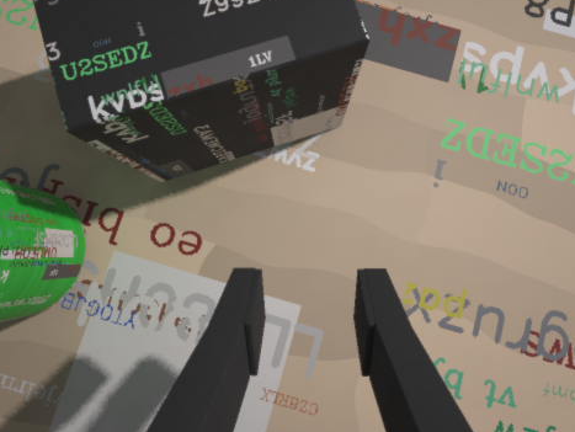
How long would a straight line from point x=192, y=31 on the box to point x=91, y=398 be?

181mm

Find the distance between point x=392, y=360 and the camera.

73mm

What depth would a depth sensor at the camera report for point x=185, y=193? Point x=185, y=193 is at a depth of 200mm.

200mm

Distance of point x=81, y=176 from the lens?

203mm

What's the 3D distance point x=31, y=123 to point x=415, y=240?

226mm

